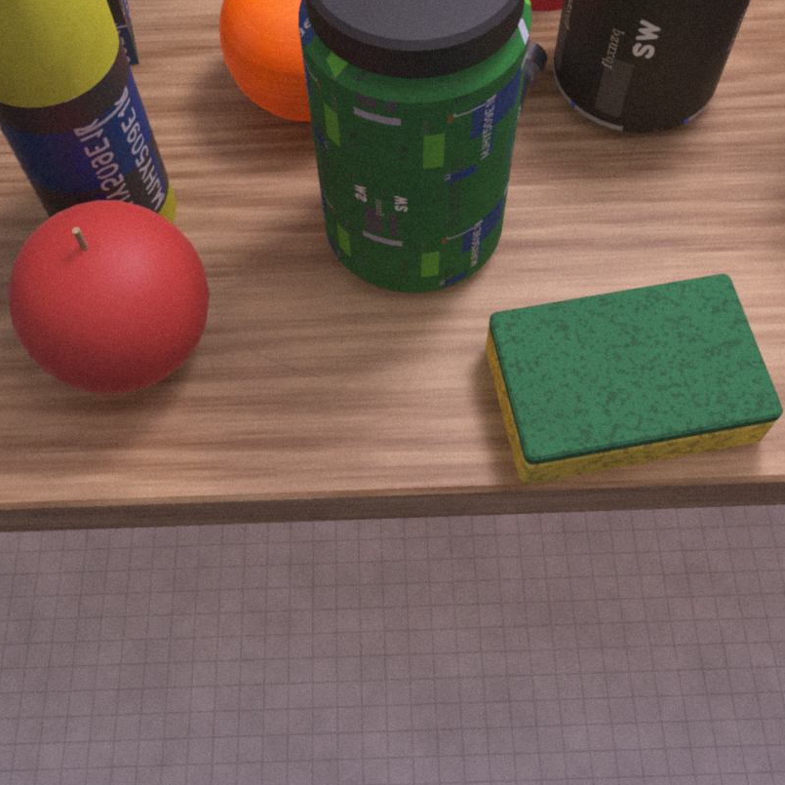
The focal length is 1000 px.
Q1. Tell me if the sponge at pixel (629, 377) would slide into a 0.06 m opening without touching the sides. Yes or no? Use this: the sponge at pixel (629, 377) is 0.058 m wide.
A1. yes

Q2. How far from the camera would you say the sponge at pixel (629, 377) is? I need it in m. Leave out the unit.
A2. 0.323

